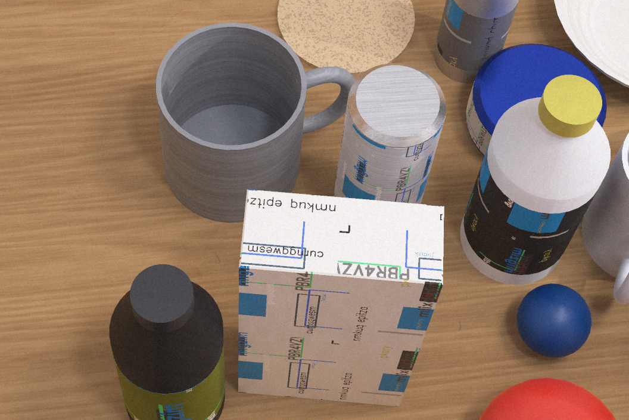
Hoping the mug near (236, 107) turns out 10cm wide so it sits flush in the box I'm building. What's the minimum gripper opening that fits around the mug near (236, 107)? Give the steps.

Depth ~ 73.2 cm
Opposite edges: (156, 84), (300, 156)
Size in pixels = sqrt((300 - 156)**2 + (156 - 84)**2) = 161 px
Focal length ~ 1240 px
Physical size = depth * size in pixels / focal length = 73.2 * 161 / 1240 = 9.5 cm
